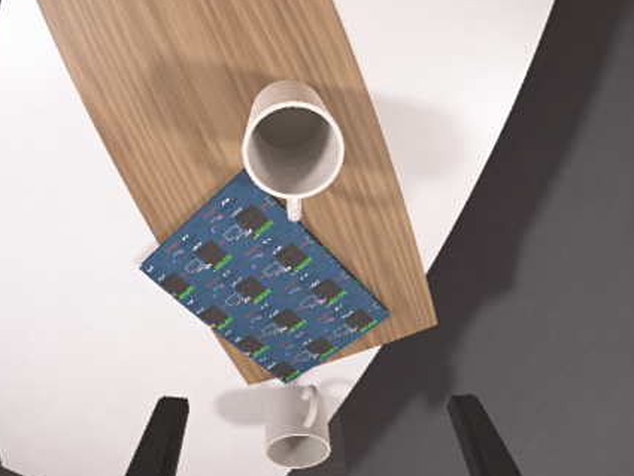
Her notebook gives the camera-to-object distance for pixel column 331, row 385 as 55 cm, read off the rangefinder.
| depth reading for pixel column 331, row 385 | 55 cm |
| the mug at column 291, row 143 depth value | 39 cm |
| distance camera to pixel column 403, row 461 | 87 cm |
